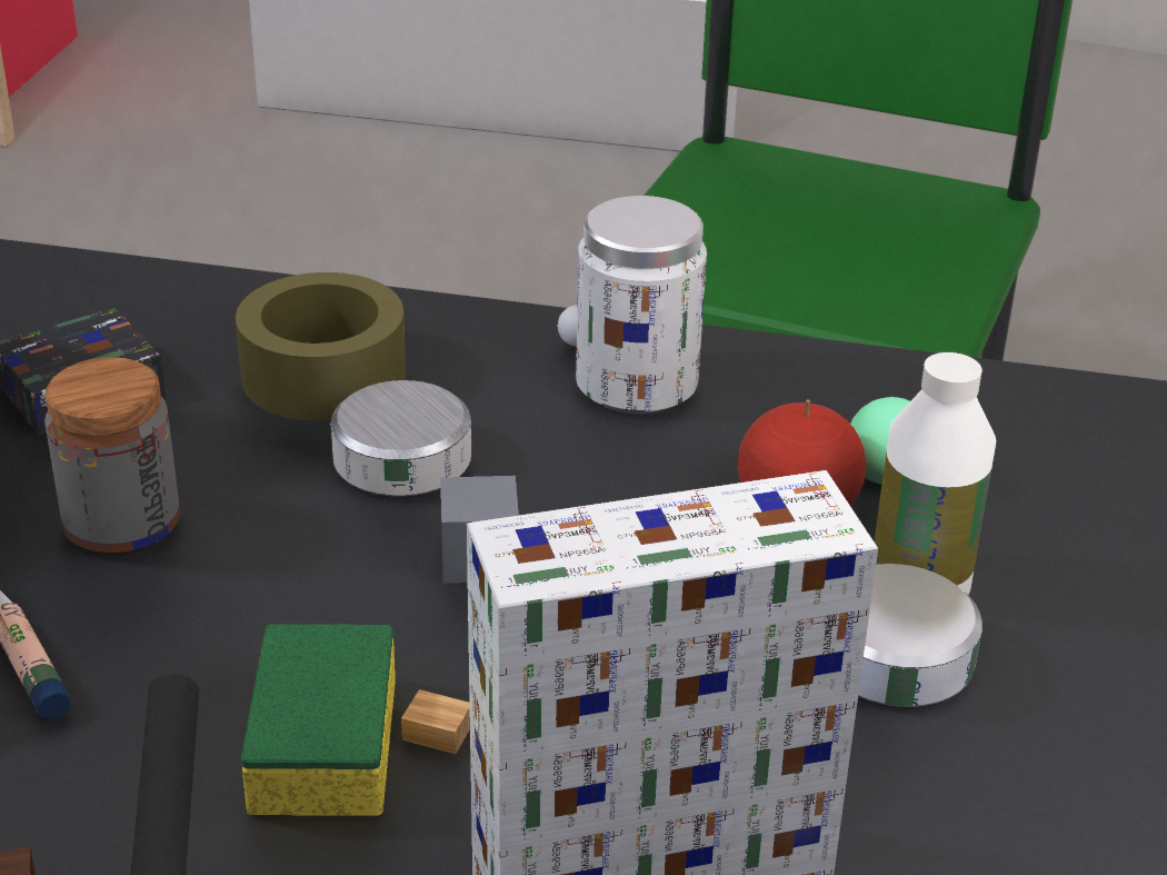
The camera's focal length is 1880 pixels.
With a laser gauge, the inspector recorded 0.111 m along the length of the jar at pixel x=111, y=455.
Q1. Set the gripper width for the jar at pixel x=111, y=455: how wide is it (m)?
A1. 0.066 m

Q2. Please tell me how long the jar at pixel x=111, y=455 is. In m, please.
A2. 0.111 m

